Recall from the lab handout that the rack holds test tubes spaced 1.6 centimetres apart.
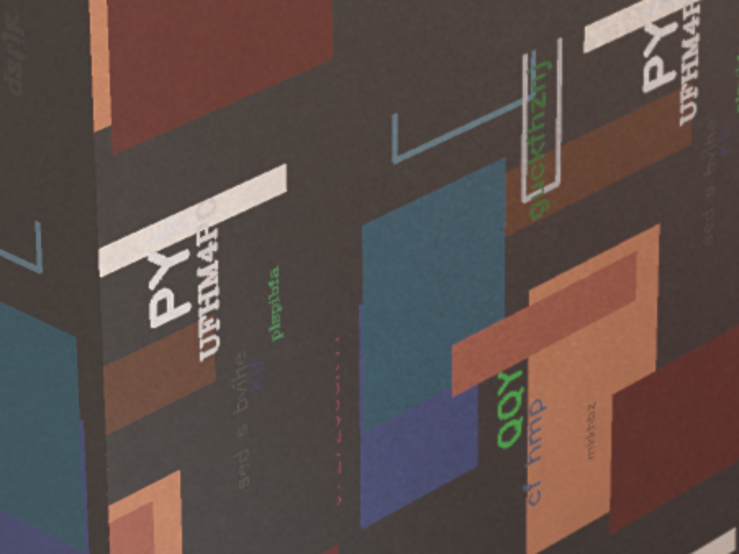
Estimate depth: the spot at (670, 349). around 39.8 centimetres
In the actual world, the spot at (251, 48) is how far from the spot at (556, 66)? around 4 centimetres
